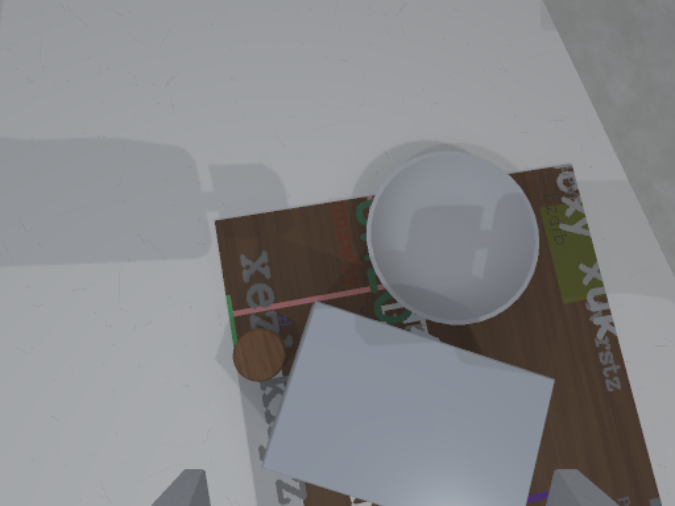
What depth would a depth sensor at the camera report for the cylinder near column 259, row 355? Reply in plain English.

The cylinder near column 259, row 355 is at a depth of 29.2 centimetres.

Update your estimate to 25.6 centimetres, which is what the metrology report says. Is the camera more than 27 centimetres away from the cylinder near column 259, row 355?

No

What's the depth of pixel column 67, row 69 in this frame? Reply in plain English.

Pixel column 67, row 69 sits 29.3 centimetres from the camera.

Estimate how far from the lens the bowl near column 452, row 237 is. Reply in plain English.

The distance between the lens and the bowl near column 452, row 237 is 29 centimetres.

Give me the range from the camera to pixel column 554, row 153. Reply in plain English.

Pixel column 554, row 153 is at a depth of 31.1 centimetres.

